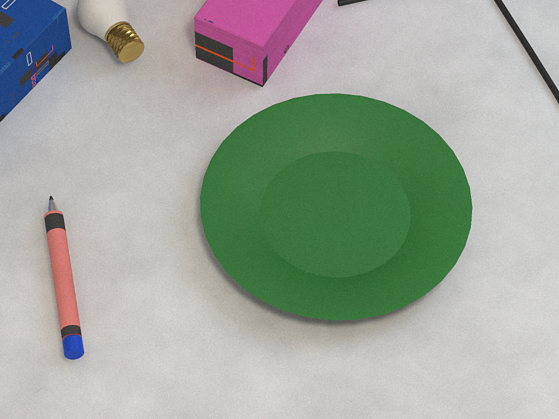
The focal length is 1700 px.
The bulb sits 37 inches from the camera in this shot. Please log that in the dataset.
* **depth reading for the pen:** 34 inches
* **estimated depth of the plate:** 35 inches
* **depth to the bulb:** 37 inches
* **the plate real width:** 6 inches
